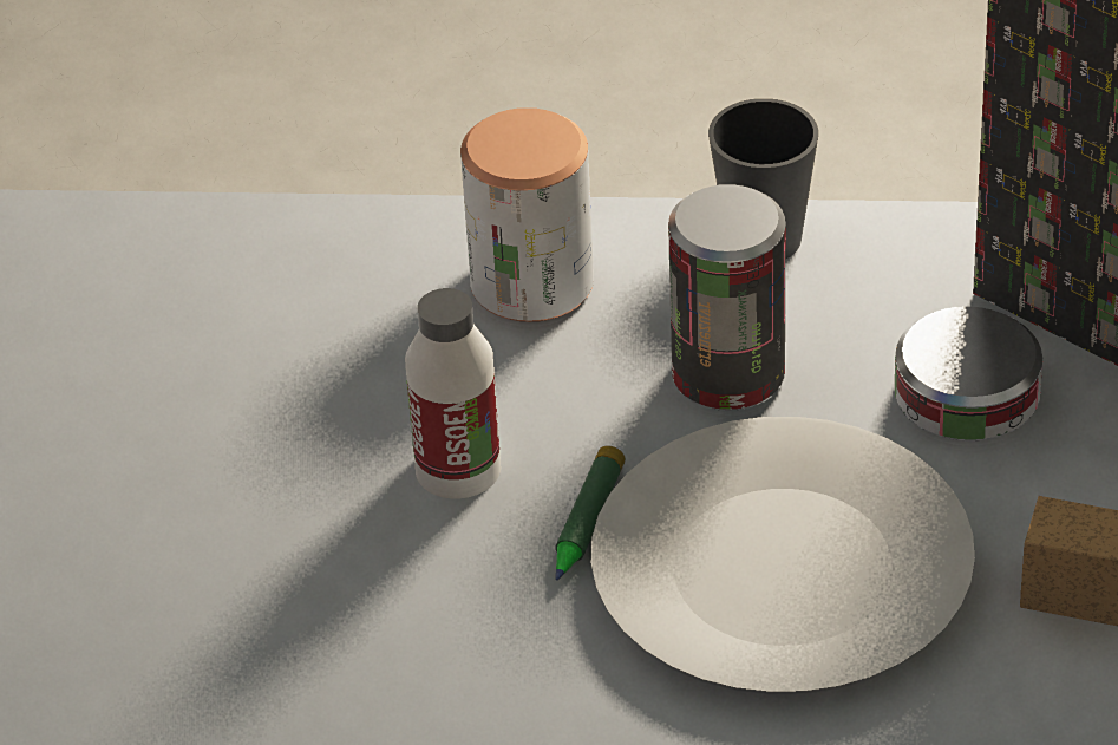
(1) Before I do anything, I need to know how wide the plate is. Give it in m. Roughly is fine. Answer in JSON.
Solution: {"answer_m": 0.2}
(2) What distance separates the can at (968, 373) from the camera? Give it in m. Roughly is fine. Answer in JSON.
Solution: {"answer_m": 2}
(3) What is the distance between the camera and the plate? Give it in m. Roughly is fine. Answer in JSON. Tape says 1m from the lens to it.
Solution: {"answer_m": 1}
